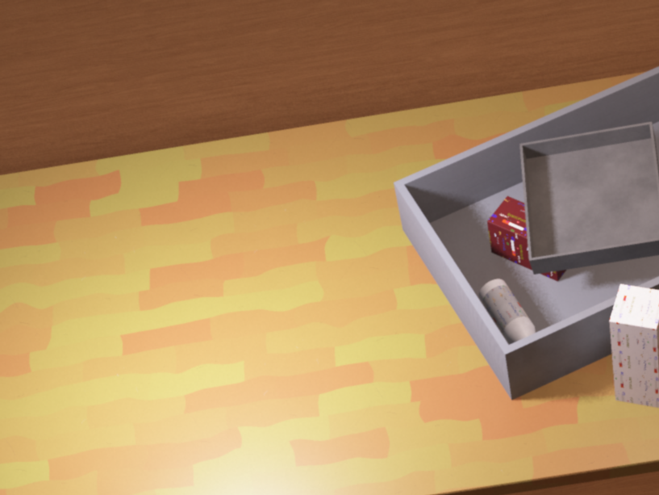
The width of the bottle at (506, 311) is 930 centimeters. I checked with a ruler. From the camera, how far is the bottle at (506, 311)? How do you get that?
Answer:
930 centimeters can't be right, so I'll go by the picture.
Physical size: about 4.6 cm
Edges: (494, 319), (518, 303)
Size in the image = sqrt((518 - 494)^2 + (319 - 303)^2) = 29 px
Focal length: about 2060 px
Distance from the camera = focal length * physical size / size in the image = 2060 * 4.6 / 29 = 326.8 cm
